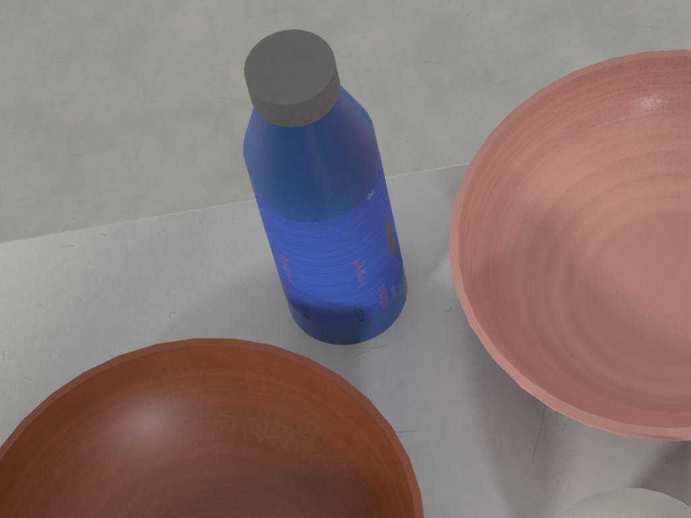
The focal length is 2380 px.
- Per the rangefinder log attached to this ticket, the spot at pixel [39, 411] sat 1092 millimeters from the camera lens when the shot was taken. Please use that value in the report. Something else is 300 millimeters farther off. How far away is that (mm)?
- 1392 millimeters
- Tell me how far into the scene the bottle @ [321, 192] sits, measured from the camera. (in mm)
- 1046 millimeters
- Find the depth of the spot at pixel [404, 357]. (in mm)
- 1153 millimeters
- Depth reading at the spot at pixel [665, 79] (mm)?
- 1167 millimeters
